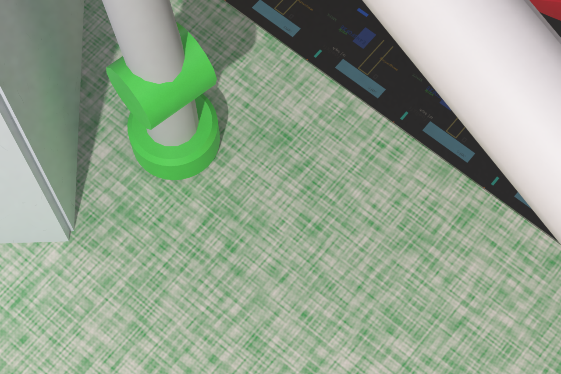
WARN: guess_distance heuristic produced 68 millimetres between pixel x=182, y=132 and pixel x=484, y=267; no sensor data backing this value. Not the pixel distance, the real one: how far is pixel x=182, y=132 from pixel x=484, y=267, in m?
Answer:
0.248 metres
